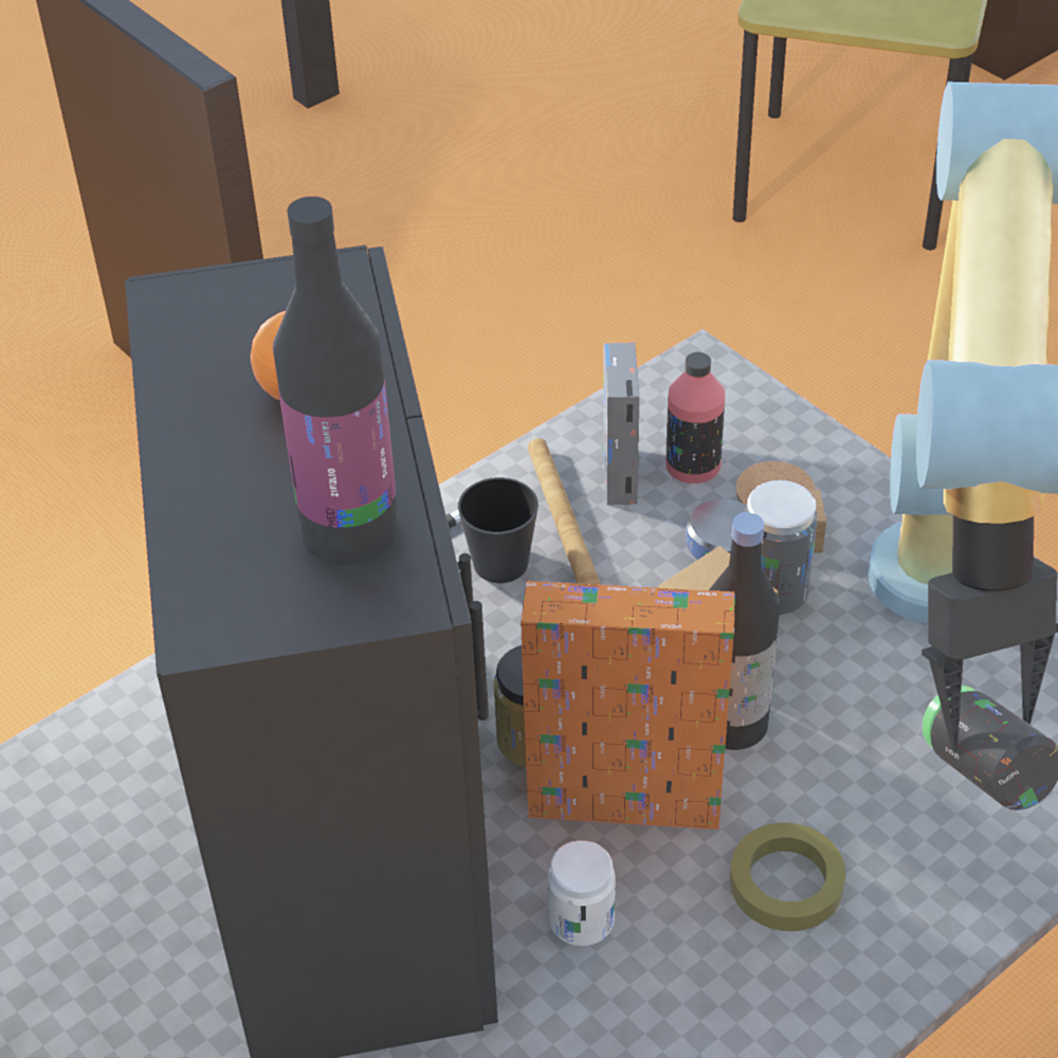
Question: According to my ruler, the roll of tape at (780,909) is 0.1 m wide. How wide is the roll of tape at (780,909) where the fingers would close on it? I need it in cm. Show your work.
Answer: Physical size = 10.0 cm (from the question)
Answer: 10.0 cm
